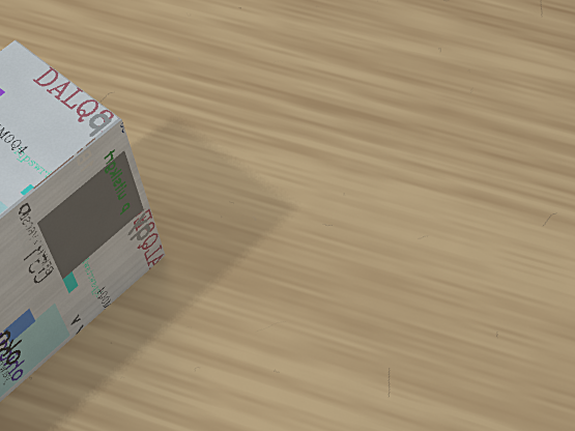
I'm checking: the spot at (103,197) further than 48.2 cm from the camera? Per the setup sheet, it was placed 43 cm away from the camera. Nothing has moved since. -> No
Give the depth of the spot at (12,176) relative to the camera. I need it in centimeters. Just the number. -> 40.5
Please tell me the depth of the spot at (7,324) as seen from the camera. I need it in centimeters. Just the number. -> 43
